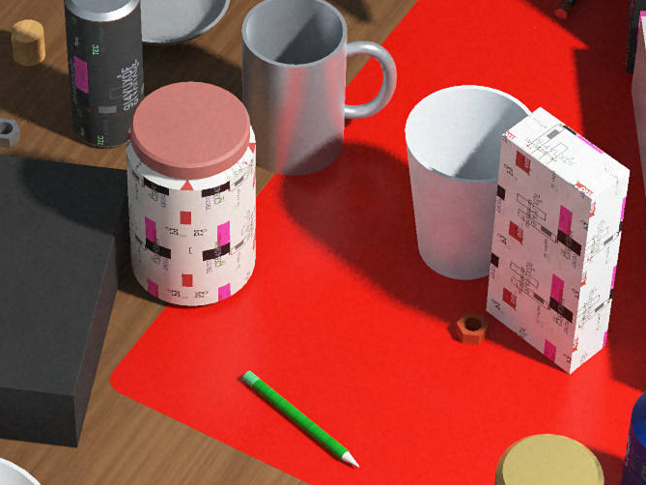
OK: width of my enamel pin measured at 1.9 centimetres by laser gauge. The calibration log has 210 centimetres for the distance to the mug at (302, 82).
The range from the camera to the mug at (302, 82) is 210 centimetres.
